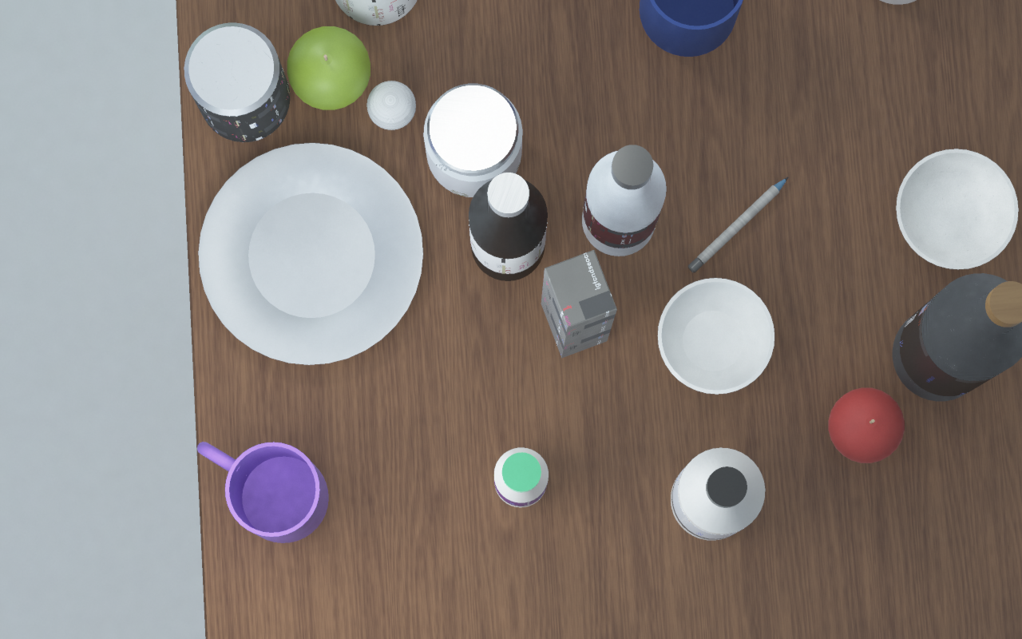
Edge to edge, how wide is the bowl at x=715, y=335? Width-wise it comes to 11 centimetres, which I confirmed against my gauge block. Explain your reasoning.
True size = 11.0 cm (your figure)
No estimate is needed, so the answer is 11.0 cm.
